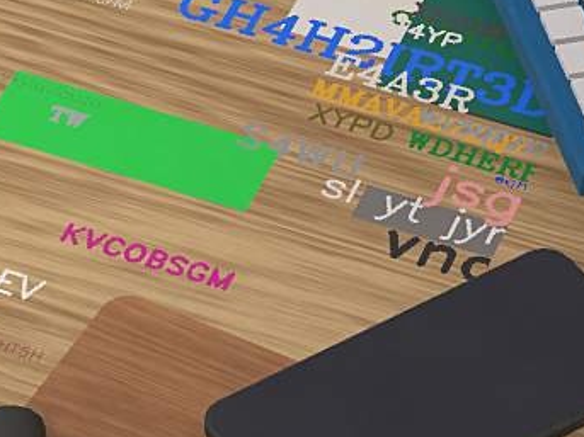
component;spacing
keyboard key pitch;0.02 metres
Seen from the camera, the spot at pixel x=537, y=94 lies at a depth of 1.3 metres.
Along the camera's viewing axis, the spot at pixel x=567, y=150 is 1.3 metres out.
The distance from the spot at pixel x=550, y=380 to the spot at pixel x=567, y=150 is 0.1 metres.
